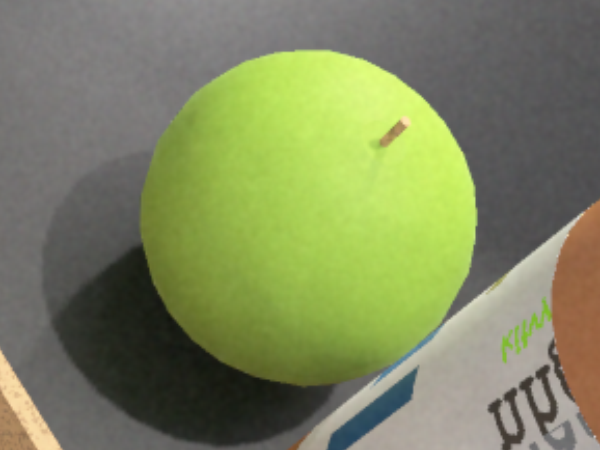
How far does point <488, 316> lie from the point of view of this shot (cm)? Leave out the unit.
39
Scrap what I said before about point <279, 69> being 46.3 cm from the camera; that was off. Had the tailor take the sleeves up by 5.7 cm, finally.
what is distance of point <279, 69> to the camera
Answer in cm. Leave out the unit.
47.8
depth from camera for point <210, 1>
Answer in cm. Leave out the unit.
56.8
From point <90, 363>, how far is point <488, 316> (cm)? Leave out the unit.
13.7
